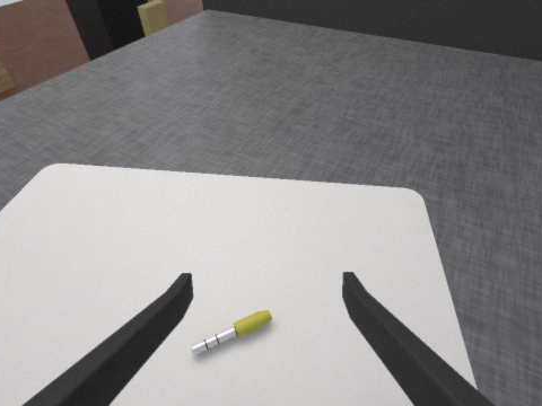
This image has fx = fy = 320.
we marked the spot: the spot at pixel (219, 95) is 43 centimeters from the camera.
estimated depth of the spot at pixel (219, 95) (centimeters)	43
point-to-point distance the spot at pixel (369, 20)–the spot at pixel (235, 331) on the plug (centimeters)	58
